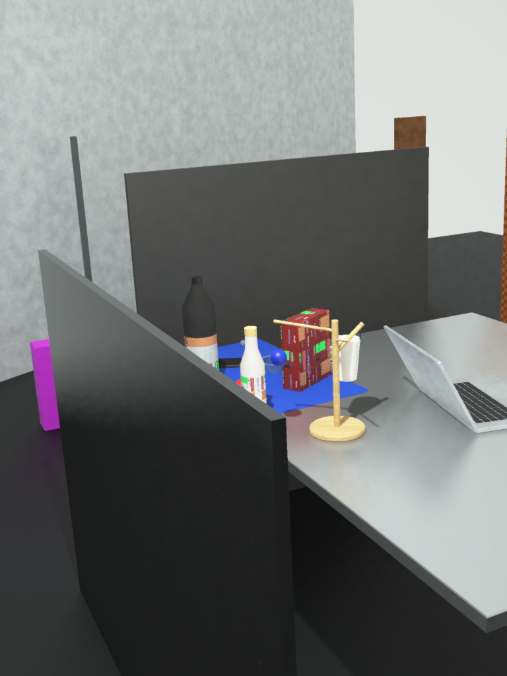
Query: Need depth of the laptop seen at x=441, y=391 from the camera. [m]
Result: 1.98 m.
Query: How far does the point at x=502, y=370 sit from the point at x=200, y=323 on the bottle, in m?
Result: 0.85 m.
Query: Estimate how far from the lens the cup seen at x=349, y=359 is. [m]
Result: 1.96 m.
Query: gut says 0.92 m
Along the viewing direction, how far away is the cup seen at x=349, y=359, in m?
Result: 1.96 m.
